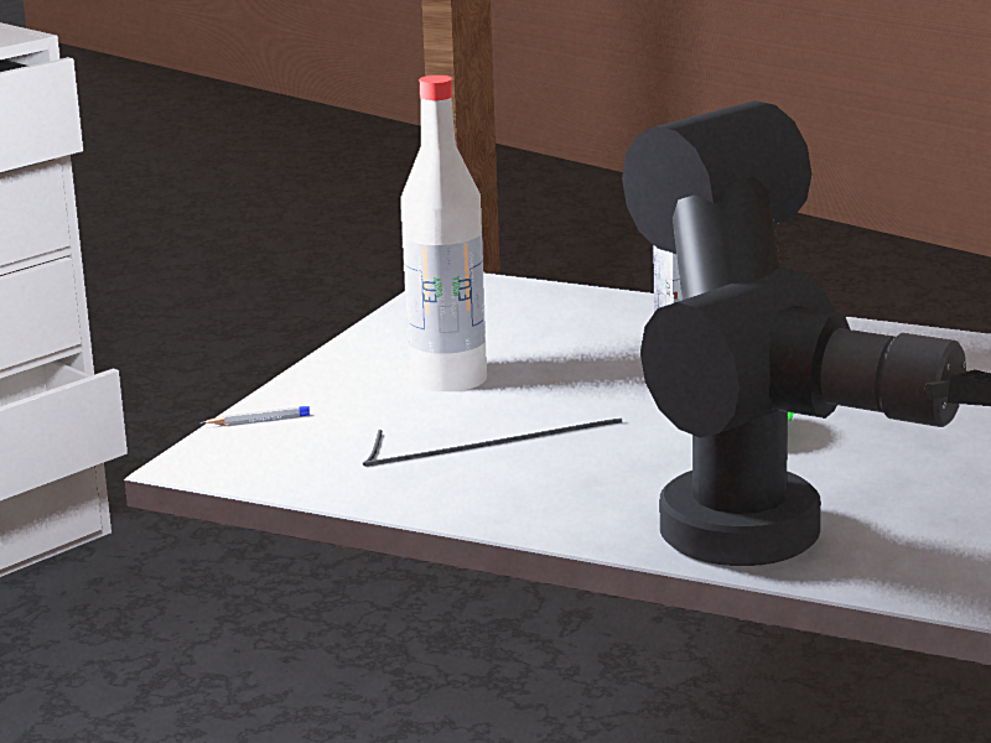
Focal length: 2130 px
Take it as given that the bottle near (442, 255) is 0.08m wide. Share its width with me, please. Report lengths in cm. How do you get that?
Real size = 8.0 cm (as stated)
There's nothing to calculate: the width is 8.0 cm.
